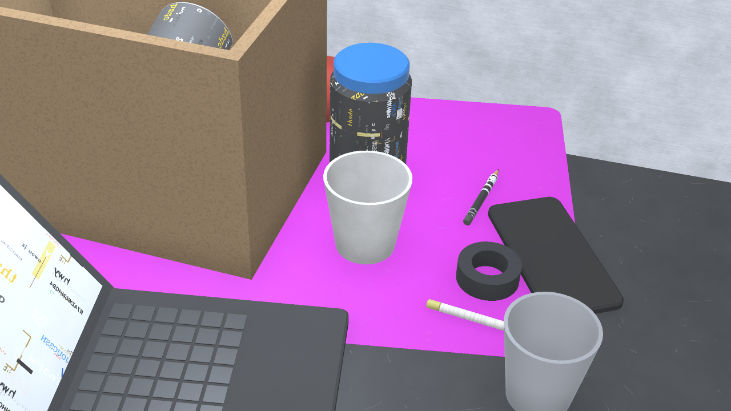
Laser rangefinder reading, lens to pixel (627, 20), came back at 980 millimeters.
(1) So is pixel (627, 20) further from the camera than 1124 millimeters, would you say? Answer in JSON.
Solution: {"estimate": false}
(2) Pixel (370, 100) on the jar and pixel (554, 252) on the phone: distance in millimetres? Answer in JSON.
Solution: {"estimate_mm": 165}
